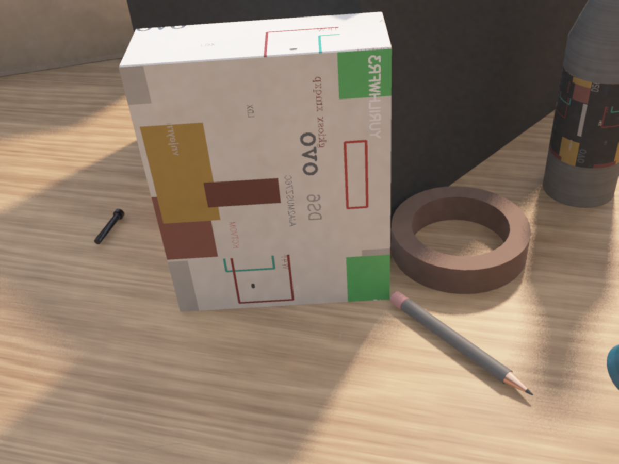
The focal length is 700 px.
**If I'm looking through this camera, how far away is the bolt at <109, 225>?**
~60.4cm

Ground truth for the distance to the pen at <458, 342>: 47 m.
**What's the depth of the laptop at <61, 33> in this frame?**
~85cm

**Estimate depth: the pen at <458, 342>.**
That 47 m doesn't fit this picture. I'd estimate 47cm.

